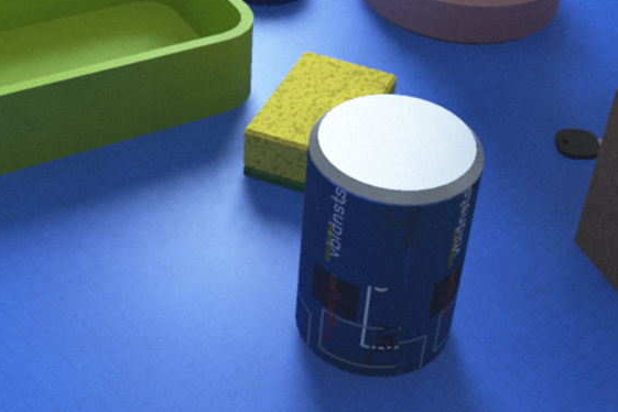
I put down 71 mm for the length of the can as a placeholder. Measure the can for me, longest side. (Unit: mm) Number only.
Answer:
125
